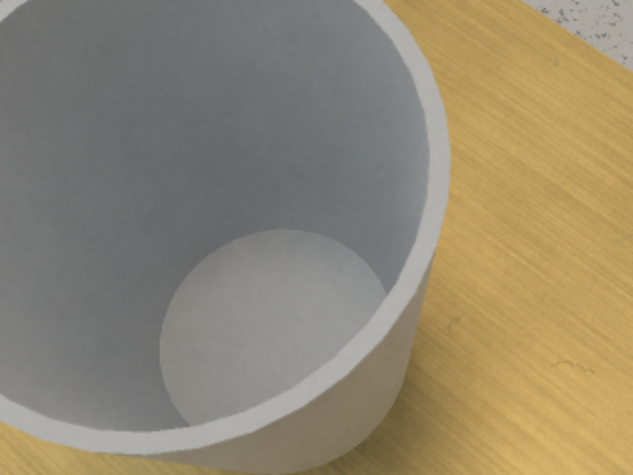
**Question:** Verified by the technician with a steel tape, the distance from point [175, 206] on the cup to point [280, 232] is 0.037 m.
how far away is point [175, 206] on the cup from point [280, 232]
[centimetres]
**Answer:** I get 3.7 centimeters.

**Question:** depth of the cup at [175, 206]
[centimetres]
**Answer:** Depth: 29.7 centimeters.

